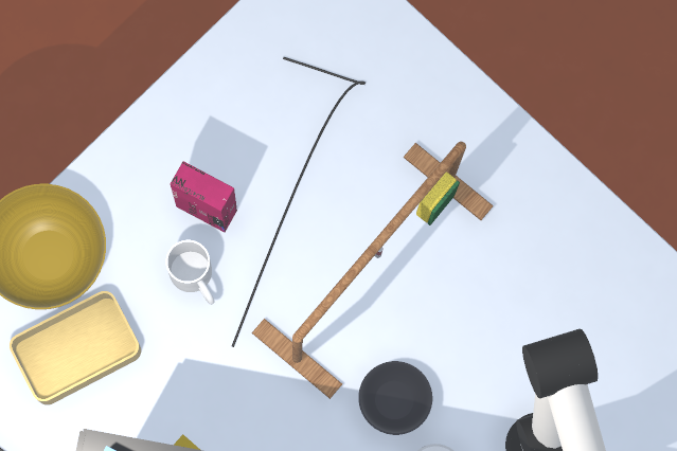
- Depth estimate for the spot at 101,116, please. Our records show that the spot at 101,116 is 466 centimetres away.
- 466 centimetres
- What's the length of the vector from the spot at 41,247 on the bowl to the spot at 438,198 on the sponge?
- 81 centimetres
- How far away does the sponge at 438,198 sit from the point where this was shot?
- 358 centimetres
